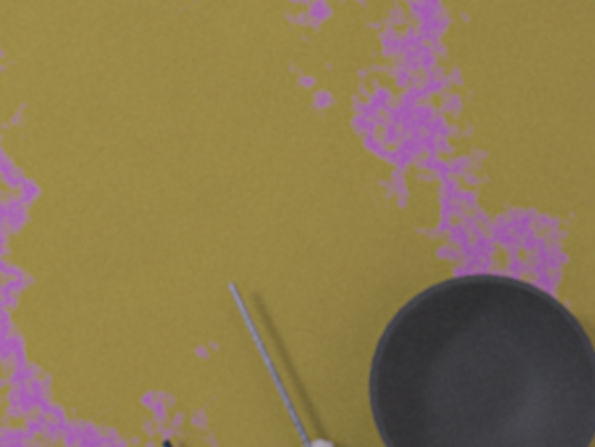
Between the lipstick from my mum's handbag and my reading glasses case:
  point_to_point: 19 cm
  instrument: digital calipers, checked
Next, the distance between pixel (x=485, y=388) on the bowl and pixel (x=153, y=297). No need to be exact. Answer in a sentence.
The vector from pixel (x=485, y=388) on the bowl to pixel (x=153, y=297) has a length of 16 cm.
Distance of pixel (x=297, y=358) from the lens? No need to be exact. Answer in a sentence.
The z-distance from the camera to pixel (x=297, y=358) is 25 cm.
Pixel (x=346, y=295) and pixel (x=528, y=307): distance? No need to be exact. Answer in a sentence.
Taking depth into account, pixel (x=346, y=295) and pixel (x=528, y=307) are 8 cm apart.
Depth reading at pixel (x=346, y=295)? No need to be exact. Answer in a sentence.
The camera depth at pixel (x=346, y=295) is 25 cm.
